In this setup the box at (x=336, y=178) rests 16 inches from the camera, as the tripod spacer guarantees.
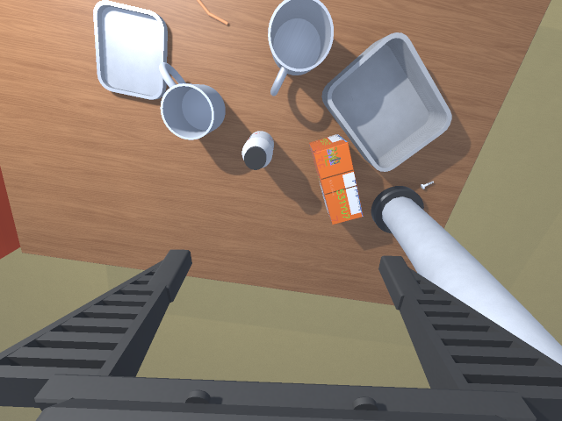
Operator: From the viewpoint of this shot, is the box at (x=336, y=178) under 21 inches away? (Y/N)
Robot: Y
